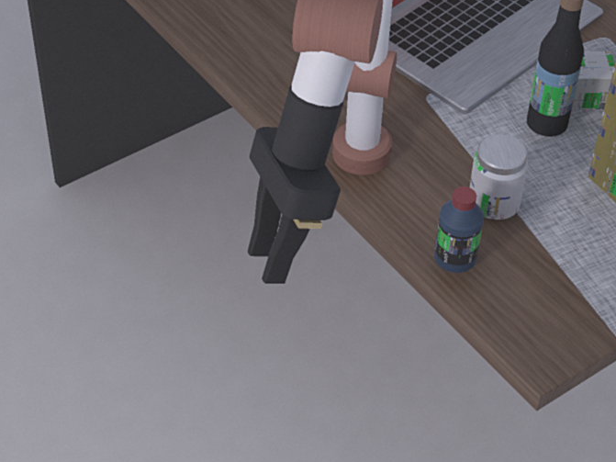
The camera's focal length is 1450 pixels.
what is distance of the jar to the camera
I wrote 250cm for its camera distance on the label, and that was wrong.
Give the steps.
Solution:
Real size ~ 11.3 cm
Edge pixels: (491, 219), (505, 135)
Size in the image = sqrt((505 - 491)**2 + (219 - 135)**2) = 85 px
Depth = focal length * real size / size in the image = 1450 * 11.3 / 85 = 192.8 cm
